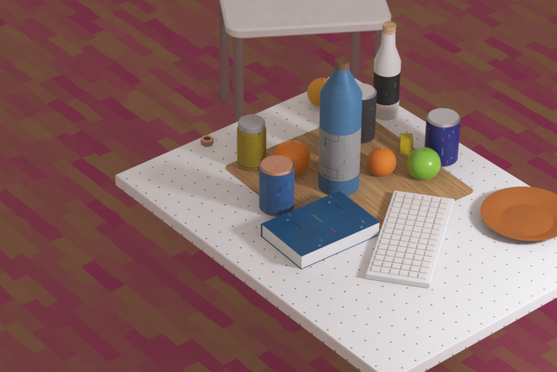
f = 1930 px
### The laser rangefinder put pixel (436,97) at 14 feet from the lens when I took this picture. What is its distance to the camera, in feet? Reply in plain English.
No need to estimate: it's 14 feet.

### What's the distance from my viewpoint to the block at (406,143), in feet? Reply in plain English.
10.5 feet from the camera.

